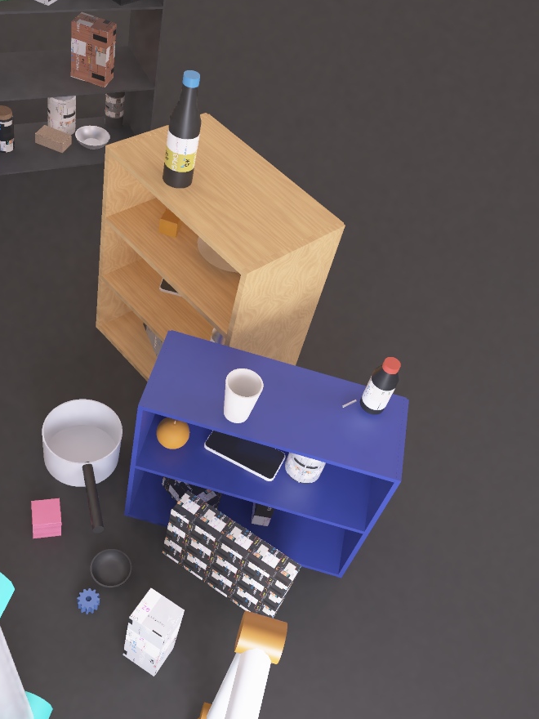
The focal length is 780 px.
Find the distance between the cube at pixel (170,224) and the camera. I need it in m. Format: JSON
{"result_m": 1.69}

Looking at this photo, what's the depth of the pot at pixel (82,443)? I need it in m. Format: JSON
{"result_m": 1.76}

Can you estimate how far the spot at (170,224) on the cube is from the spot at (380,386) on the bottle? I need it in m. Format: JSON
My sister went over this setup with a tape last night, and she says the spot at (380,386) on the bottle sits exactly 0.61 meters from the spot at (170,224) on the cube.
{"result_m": 0.61}

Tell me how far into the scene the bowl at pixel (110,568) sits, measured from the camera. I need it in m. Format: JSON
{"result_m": 1.59}

